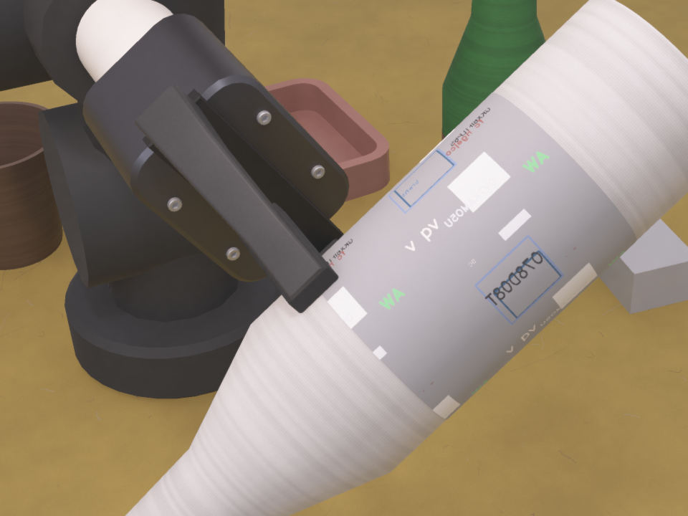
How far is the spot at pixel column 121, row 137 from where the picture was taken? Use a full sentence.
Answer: The spot at pixel column 121, row 137 sits 42.4 centimetres from the camera.
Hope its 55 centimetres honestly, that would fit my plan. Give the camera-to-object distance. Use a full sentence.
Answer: The range from the camera to the spot at pixel column 121, row 137 is 42.4 centimetres.
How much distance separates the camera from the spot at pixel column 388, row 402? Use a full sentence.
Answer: The spot at pixel column 388, row 402 sits 34.2 centimetres from the camera.
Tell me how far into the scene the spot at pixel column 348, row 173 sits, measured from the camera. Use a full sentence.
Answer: In camera coordinates, the spot at pixel column 348, row 173 has a depth of 79.6 centimetres.
